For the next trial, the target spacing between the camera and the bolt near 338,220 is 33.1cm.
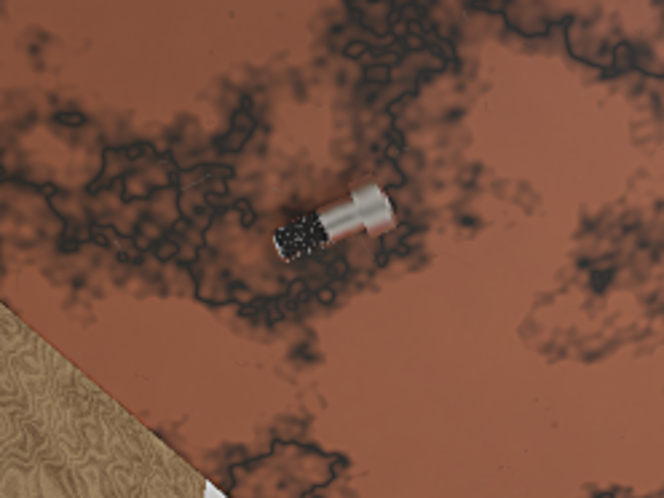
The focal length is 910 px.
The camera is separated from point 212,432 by 31.7cm.
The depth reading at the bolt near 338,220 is 27.6cm.
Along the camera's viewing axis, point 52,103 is 26.9cm out.
